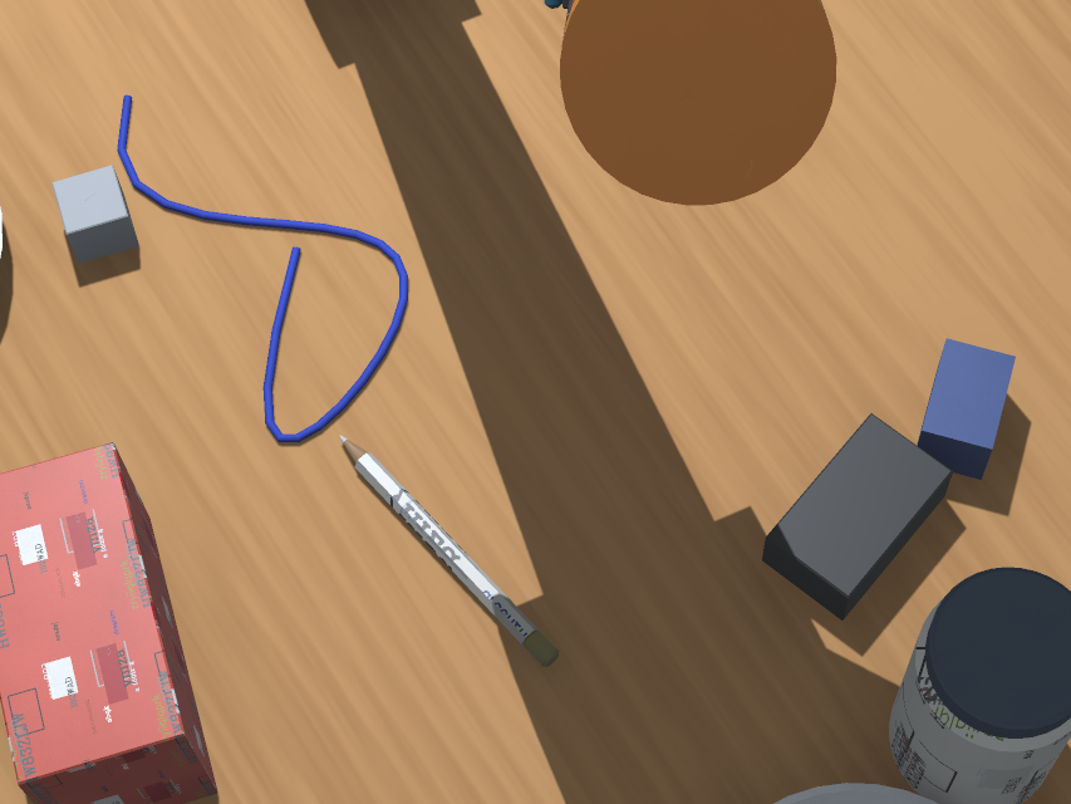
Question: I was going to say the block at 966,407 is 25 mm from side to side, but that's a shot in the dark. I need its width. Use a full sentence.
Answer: The width of the block at 966,407 is 29 mm.

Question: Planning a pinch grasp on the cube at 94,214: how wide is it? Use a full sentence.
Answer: The width of the cube at 94,214 is 26 mm.

